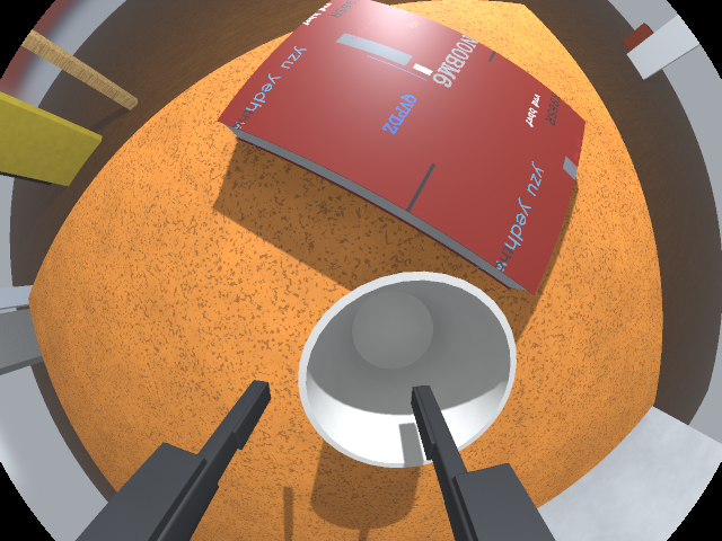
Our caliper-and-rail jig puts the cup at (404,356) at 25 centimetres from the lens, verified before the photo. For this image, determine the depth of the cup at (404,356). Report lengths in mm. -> 250
